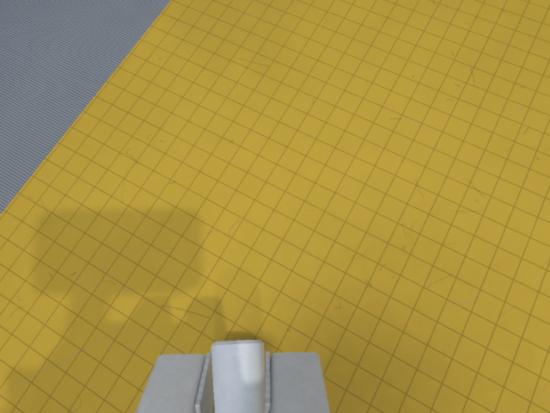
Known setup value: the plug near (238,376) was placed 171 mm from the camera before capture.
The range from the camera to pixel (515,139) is 226 mm.
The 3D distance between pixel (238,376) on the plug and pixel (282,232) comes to 77 mm.
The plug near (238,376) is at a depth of 171 mm.
